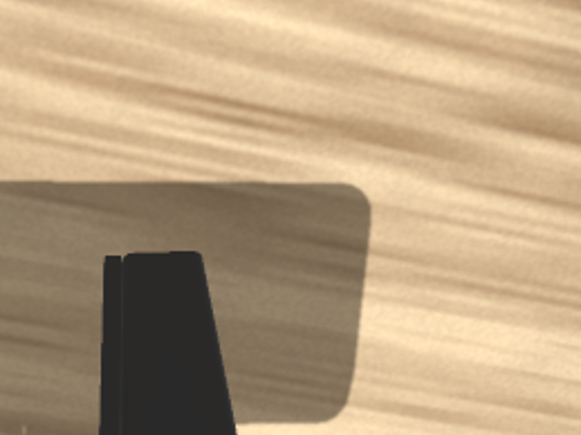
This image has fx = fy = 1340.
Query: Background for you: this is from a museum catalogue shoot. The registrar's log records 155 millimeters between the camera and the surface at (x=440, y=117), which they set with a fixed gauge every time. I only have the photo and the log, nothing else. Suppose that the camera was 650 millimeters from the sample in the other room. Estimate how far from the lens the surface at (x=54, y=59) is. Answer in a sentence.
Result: The distance from the camera to the surface at (x=54, y=59) is 143 millimeters.
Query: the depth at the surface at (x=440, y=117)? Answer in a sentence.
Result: The z-distance from the camera to the surface at (x=440, y=117) is 155 millimeters.
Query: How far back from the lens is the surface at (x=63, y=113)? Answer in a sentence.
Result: The depth of the surface at (x=63, y=113) is 147 millimeters.
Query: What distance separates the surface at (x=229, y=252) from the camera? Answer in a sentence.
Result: Measured from the camera, the surface at (x=229, y=252) is 161 millimeters away.
